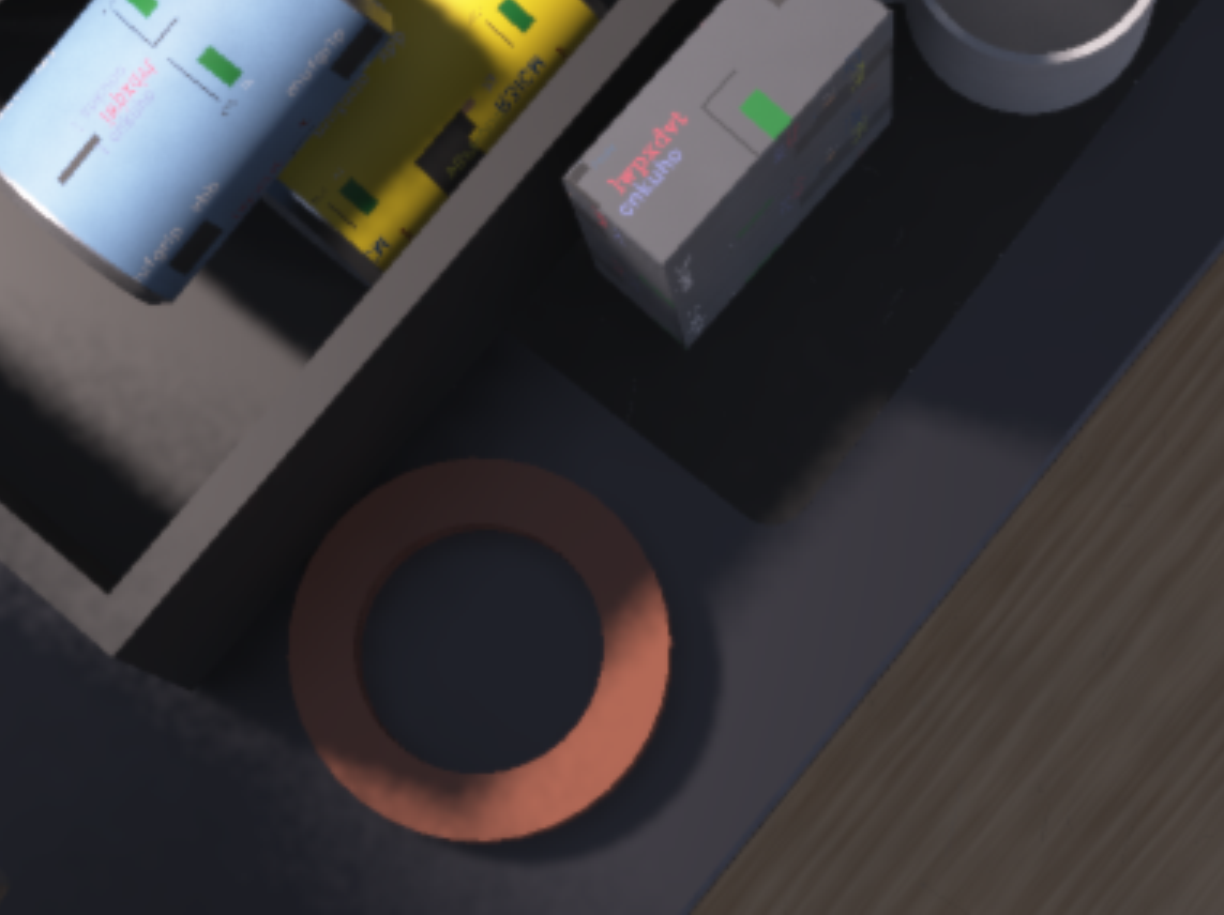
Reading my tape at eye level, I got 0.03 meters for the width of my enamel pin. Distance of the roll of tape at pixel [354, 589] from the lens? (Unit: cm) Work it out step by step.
Actual size ≈ 11.5 cm
Opposite edges: (290, 651), (669, 651)
Size in the image = 669 − 290 = 379 px
Focal length ≈ 5160 px
Depth = focal length × actual size ÷ size in the image = 5160 × 11.5 ÷ 379 = 156.6 cm
